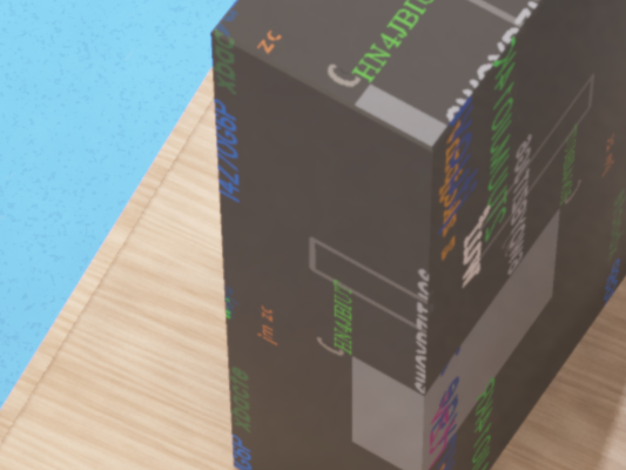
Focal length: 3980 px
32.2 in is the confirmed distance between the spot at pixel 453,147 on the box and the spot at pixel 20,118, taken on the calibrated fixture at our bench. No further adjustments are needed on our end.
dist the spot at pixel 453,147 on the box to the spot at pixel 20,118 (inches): 32.2
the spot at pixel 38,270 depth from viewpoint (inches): 65.9
